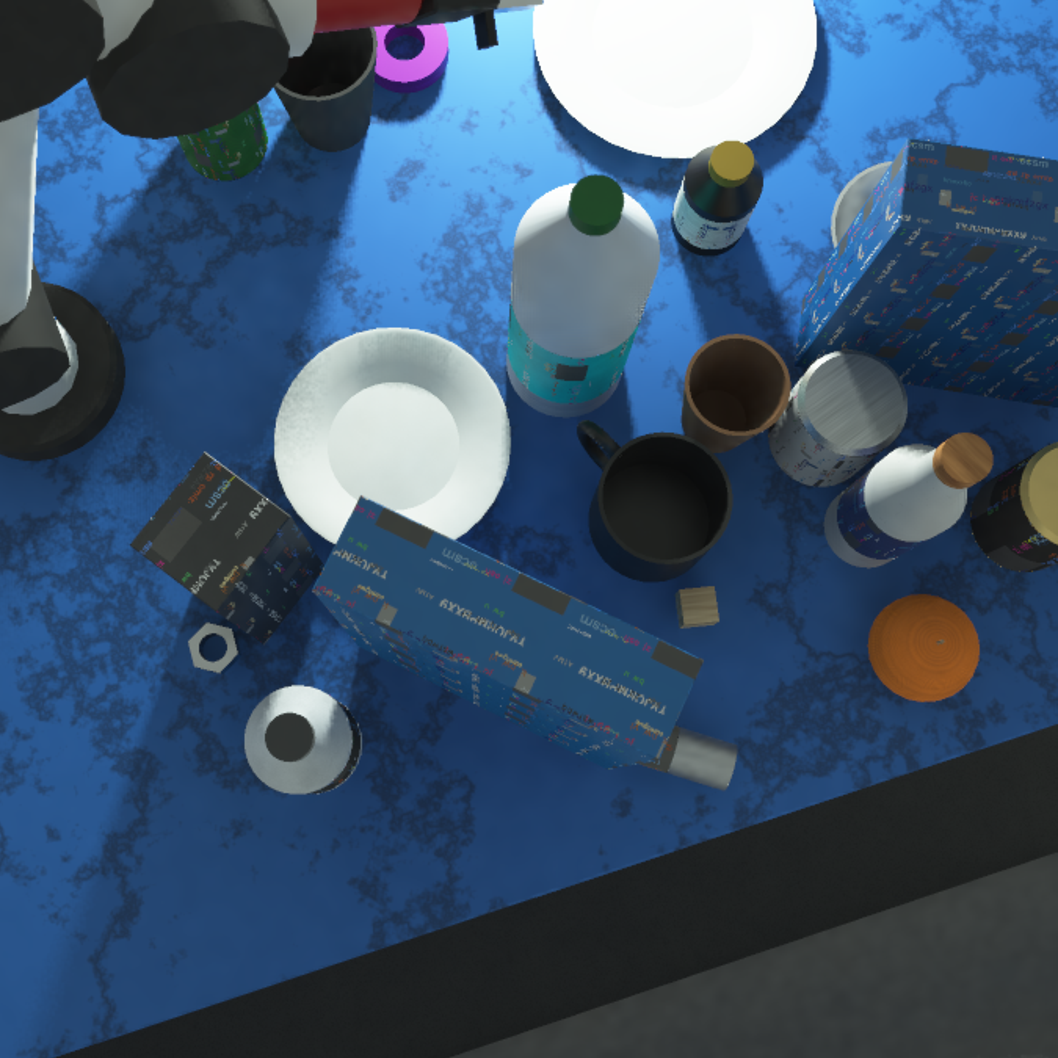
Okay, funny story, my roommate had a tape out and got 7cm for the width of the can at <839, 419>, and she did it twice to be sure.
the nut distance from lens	106cm.
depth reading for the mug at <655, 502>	109cm.
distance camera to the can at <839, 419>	99cm.
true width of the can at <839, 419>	7cm.
